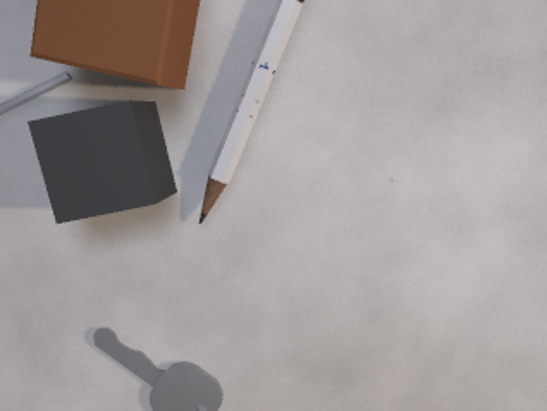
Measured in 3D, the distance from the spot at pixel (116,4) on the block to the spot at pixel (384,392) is 168 mm.
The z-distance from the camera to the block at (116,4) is 203 mm.
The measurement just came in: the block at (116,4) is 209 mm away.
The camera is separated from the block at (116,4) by 209 mm.
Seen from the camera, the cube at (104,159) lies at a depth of 222 mm.
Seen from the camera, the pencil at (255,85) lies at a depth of 242 mm.
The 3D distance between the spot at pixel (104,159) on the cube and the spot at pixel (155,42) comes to 42 mm.
